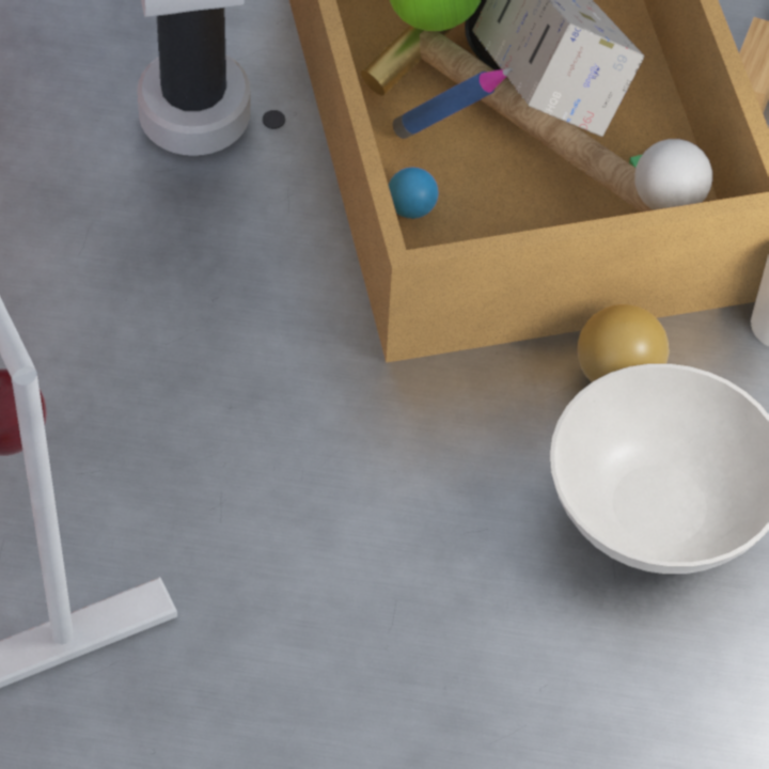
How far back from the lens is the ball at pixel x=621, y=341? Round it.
1.8 meters.

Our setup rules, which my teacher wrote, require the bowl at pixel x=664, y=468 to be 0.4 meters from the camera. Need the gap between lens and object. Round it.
1.9 meters.

